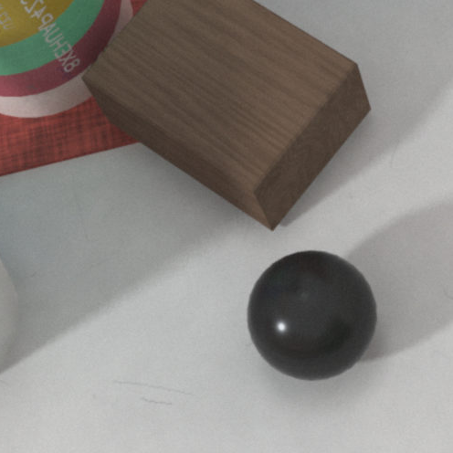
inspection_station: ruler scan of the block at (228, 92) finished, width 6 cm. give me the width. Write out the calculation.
Real size ≈ 6.0 cm (your figure)
No estimate is needed, so the answer is 6.0 cm.
